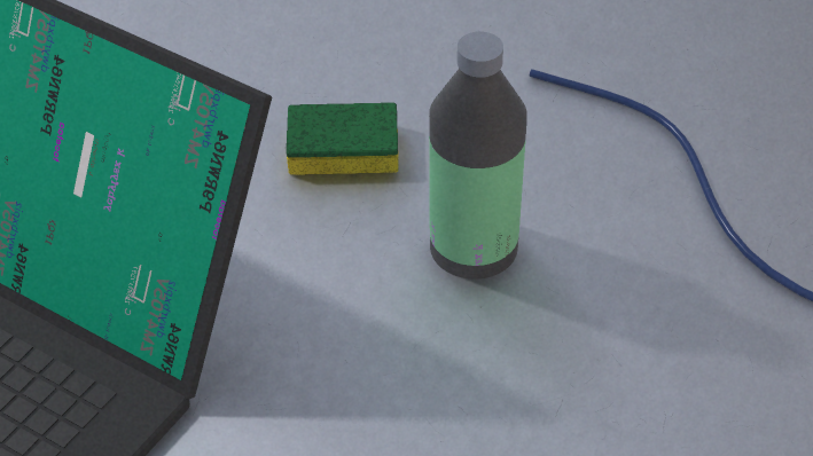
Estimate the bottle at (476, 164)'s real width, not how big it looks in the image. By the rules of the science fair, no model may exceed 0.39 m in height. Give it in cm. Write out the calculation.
Depth ≈ 92.4 cm
Edges: (429, 155), (524, 155)
Span in pixels = 524 − 429 = 95 px
Focal length ≈ 1340 px
True span = depth × span in pixels ÷ focal length = 92.4 × 95 ÷ 1340 = 6.6 cm
